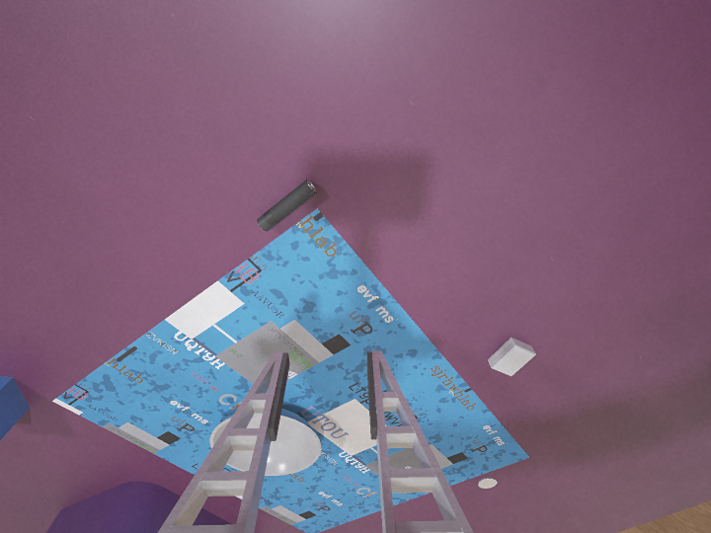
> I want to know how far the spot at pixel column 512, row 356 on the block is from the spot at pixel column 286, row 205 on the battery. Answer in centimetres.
About 22.2 centimetres
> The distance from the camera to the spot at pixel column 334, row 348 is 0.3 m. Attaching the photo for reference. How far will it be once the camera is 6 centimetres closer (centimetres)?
24 centimetres
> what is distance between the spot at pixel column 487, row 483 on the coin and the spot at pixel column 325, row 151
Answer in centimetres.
About 43.9 centimetres
